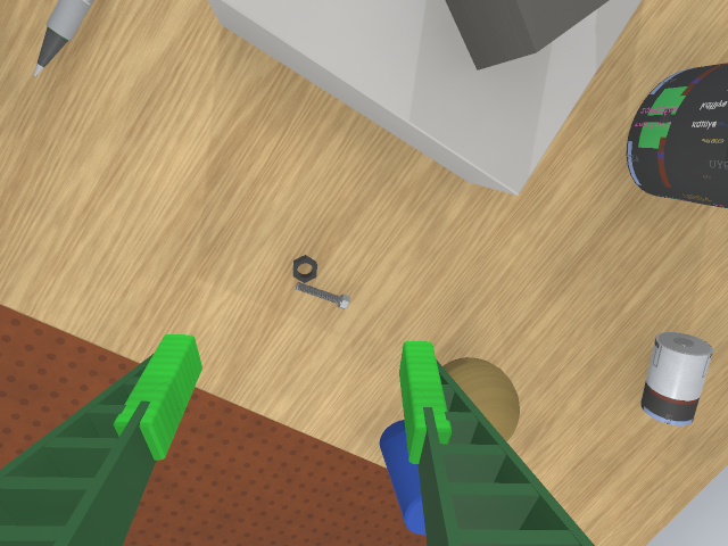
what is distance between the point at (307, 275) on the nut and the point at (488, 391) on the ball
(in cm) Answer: Around 12.2 cm.
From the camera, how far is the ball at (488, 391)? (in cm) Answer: It's 22.3 cm away.
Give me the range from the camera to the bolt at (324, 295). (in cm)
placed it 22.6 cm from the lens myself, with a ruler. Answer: That's given as 22.6 cm.
